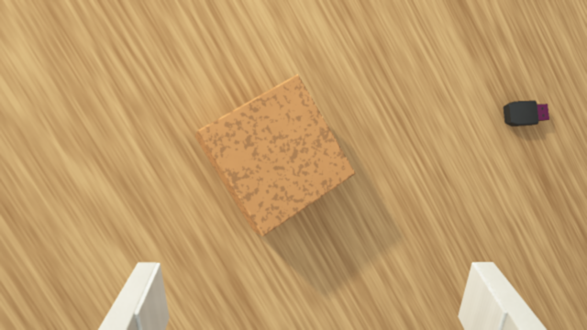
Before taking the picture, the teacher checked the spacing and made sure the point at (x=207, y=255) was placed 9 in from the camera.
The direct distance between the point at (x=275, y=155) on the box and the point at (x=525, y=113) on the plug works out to 8 in.
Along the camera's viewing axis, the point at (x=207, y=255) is 9 in out.
